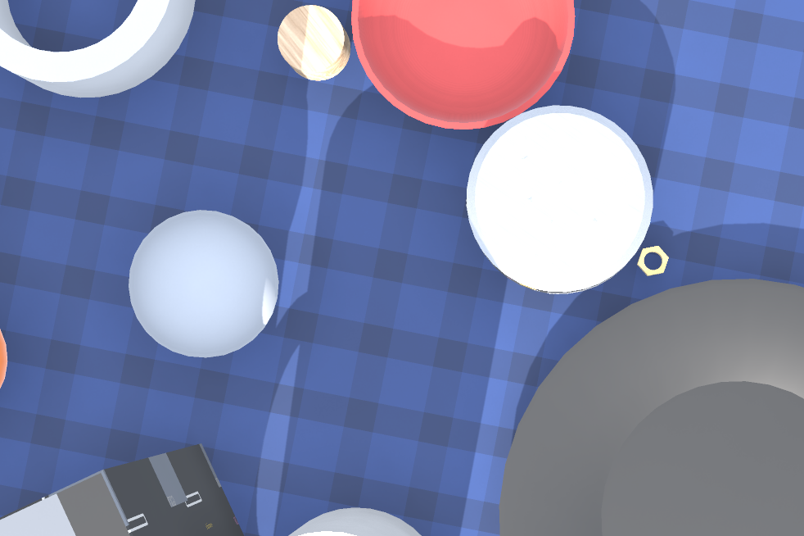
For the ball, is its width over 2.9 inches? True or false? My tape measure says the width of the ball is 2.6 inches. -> False
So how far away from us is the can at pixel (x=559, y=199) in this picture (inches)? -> 31.9 inches
